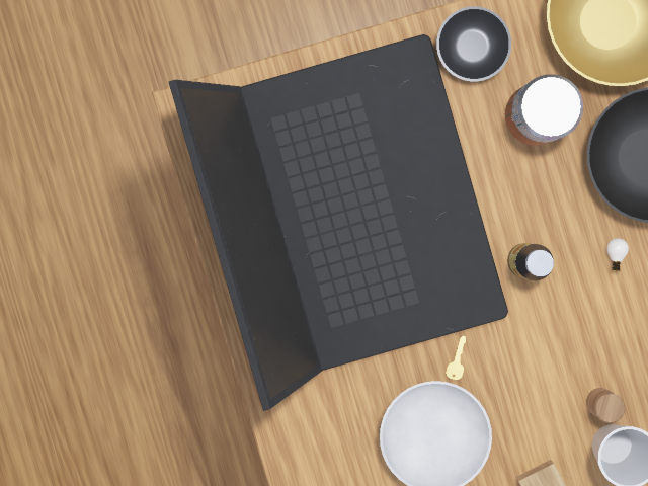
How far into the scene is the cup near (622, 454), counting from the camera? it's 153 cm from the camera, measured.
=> 153 cm
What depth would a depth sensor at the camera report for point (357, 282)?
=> 152 cm
